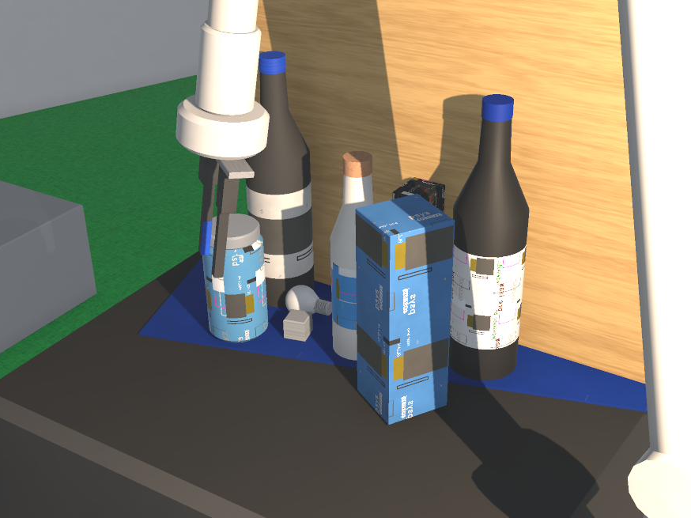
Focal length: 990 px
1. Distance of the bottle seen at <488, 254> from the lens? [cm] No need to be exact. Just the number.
98
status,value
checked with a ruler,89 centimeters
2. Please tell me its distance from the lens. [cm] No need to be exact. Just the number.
89
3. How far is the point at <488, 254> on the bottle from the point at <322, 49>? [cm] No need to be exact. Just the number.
28
